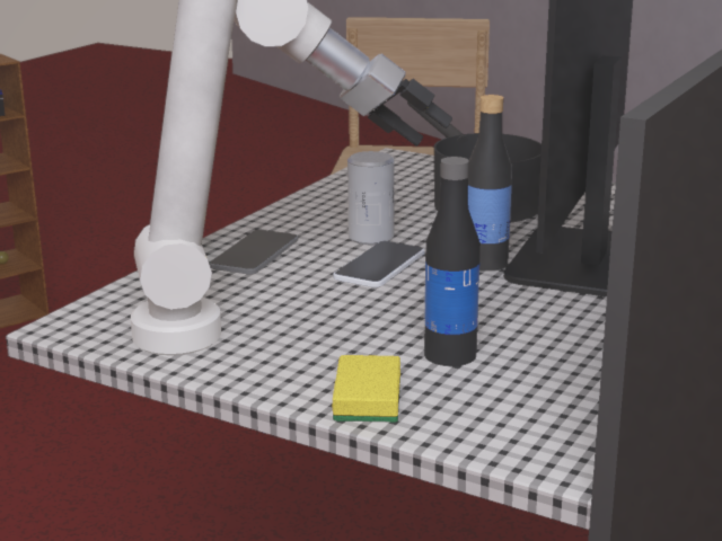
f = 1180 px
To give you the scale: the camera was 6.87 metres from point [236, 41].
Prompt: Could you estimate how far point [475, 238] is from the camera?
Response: 1.33 metres

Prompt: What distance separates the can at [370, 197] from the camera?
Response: 1.72 metres

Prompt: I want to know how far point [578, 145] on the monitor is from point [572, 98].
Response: 0.09 metres

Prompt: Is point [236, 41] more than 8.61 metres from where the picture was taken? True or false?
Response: False

